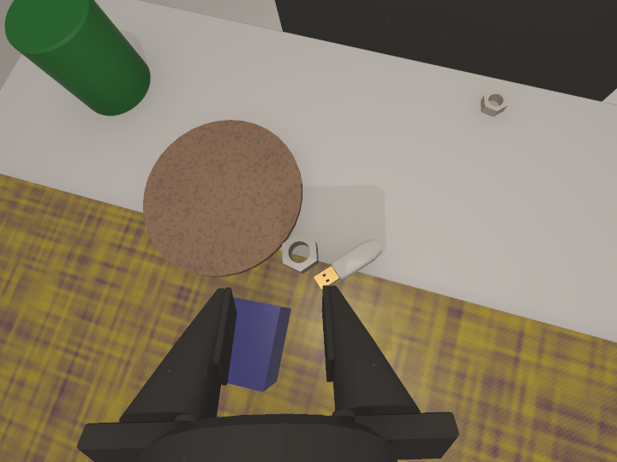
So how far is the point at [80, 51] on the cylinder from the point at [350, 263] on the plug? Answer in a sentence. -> In the real scene, the point at [80, 51] on the cylinder and the point at [350, 263] on the plug are separated by 19.1 cm, point to point.
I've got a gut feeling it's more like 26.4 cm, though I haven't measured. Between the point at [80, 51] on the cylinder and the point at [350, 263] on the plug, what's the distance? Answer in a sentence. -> Measured point to point, the point at [80, 51] on the cylinder and the point at [350, 263] on the plug are 19.1 cm apart.
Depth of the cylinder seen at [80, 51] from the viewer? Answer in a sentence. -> The camera depth at the cylinder seen at [80, 51] is 20.5 cm.
